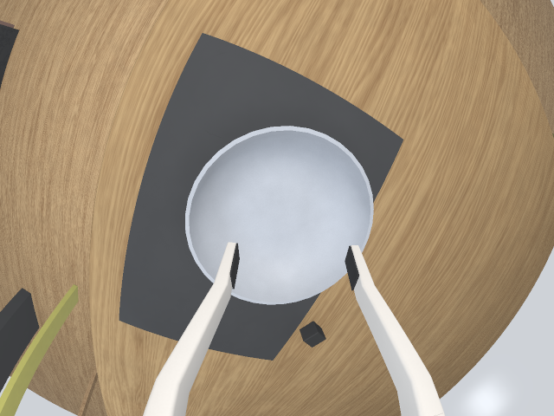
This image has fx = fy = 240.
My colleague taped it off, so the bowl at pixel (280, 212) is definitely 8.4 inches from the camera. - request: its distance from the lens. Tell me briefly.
Depth: 8.4 inches.
